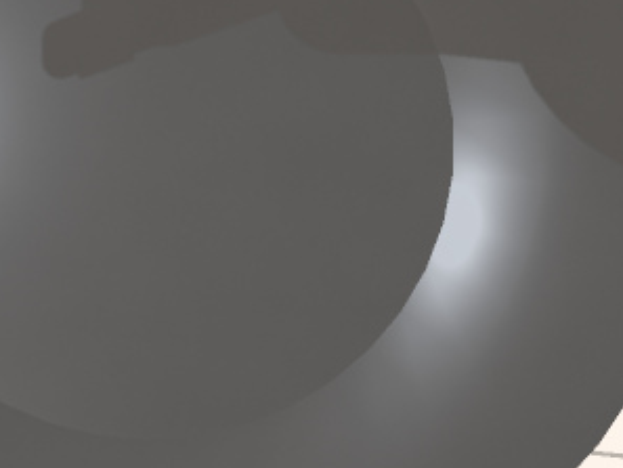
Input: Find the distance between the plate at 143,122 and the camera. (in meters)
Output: 0.2 m
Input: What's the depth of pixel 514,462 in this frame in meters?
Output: 0.22 m
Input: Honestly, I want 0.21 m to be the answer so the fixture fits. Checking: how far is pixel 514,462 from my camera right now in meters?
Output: 0.22 m
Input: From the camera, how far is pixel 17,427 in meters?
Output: 0.21 m
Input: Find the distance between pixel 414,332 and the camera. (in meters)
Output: 0.22 m
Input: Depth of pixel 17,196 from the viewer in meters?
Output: 0.2 m
